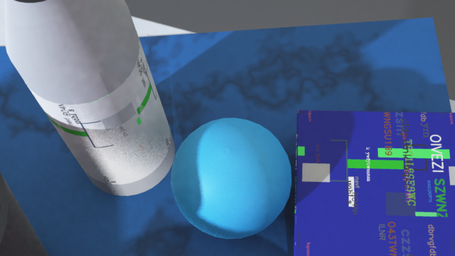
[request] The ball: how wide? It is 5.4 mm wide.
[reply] That 5.4 mm doesn't fit this picture. I'd estimate 5.4 cm.
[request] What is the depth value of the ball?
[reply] 29.1 cm
